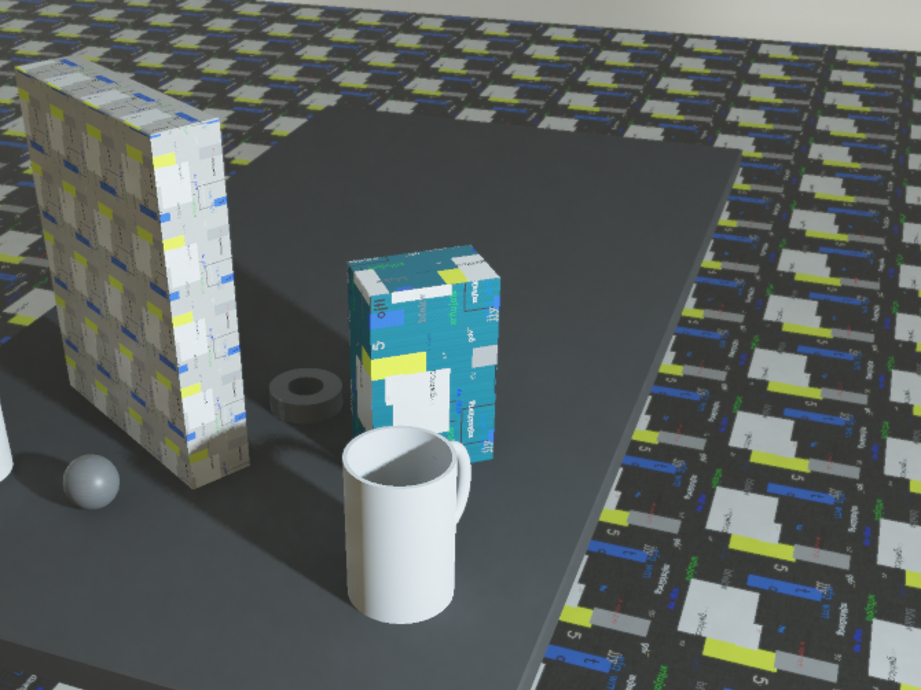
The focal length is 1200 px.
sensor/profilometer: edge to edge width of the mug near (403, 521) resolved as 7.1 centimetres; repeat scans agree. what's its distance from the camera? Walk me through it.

True size = 7.1 cm (from the question)
Edges: (345, 525), (454, 525)
Size in pixels = 454 − 345 = 109 px
Distance from the camera = focal length × true size ÷ size in pixels = 1200 × 7.1 ÷ 109 = 78.2 cm
